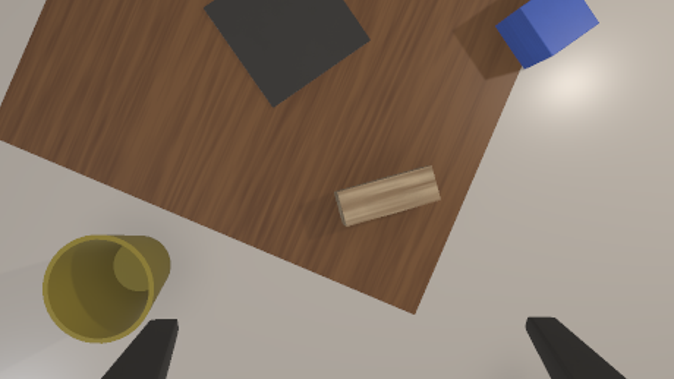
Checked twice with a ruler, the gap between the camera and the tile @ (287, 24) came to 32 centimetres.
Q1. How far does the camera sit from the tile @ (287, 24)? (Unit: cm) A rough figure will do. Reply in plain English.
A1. The scene depth at the tile @ (287, 24) is 32 centimetres.

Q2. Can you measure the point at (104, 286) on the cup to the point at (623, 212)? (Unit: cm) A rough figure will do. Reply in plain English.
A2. As the crow flies, the point at (104, 286) on the cup to the point at (623, 212) is 34 centimetres.

